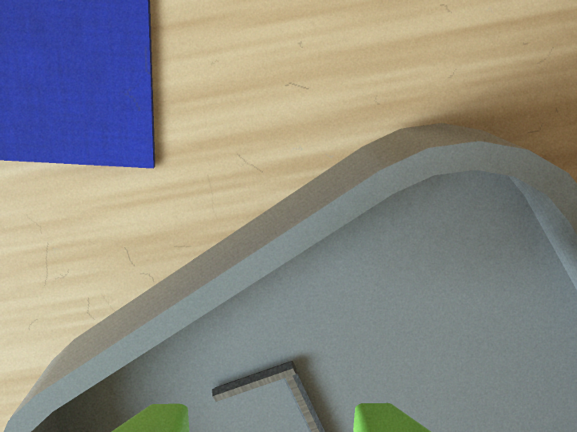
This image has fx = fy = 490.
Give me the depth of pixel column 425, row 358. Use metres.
Looks like 0.144m.
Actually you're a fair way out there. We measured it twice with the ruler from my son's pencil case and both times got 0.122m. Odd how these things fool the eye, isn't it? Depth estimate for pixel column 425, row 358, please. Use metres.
The camera is 0.122m from pixel column 425, row 358.
